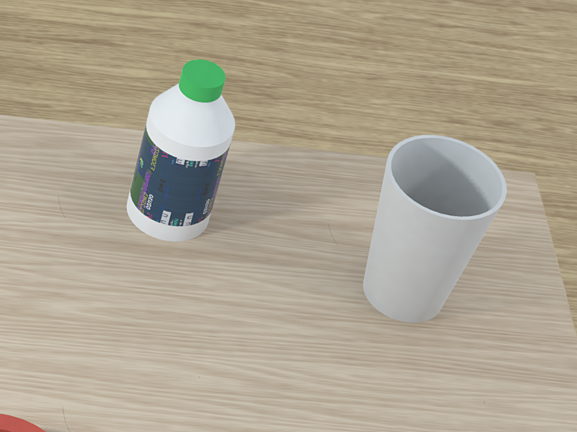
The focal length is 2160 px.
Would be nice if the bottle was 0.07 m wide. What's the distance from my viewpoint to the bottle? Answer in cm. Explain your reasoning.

True size ≈ 5.9 cm
Edge pixels: (142, 139), (225, 160)
Size in pixels = √((225 − 142)² + (160 − 139)²) = 86 px
Distance from the camera = focal length × true size ÷ size in pixels = 2160 × 5.9 ÷ 86 = 148.2 cm
